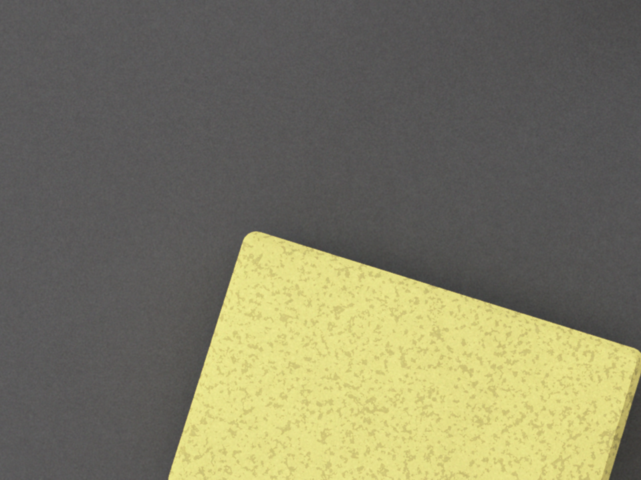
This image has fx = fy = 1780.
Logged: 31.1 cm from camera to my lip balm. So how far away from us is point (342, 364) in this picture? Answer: I'd estimate 41.1 cm.
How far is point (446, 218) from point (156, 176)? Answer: Just about 7.2 cm.
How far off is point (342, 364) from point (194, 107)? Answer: roughly 7.8 cm
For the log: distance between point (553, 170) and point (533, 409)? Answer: The distance is about 6.4 cm.
